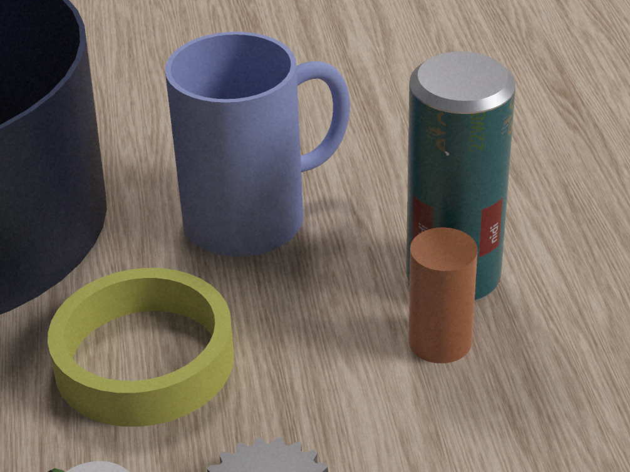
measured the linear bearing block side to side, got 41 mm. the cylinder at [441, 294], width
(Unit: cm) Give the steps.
Distance ~ 68.6 cm
Opposite edges: (409, 294), (474, 296)
Apparent span = sqrt((474 - 409)**2 + (296 - 294)**2) = 65 px
Focal length ~ 1360 px
Physical span = distance * apparent span / focal length = 68.6 * 65 / 1360 = 3.3 cm
